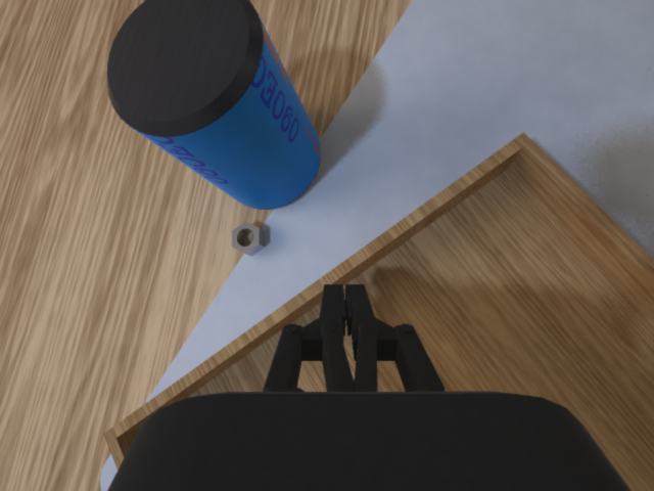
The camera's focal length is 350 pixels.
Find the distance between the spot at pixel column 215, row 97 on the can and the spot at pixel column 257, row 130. Just about 26 millimeters.
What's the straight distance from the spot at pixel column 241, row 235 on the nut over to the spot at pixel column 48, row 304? Around 165 millimeters.
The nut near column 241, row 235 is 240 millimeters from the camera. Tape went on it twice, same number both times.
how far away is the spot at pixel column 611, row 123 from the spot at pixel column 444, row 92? I get 98 millimeters.
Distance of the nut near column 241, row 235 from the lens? No need to estimate: it's 240 millimeters.
